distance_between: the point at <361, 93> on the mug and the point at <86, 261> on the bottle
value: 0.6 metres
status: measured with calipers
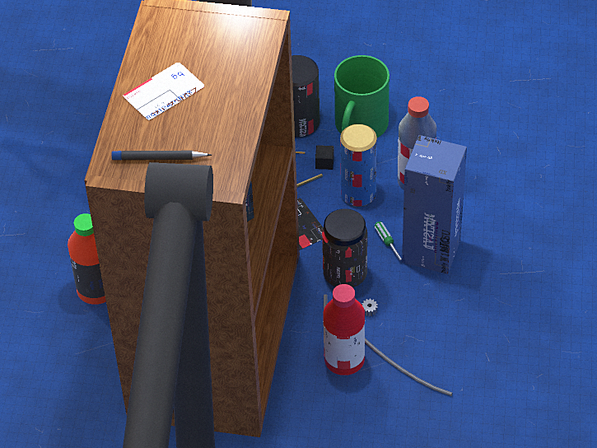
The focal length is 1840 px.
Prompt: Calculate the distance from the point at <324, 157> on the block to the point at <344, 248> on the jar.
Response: approx. 0.26 metres

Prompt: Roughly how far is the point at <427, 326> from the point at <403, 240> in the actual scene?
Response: approx. 0.14 metres

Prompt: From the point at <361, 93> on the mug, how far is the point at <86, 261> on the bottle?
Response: 0.6 metres

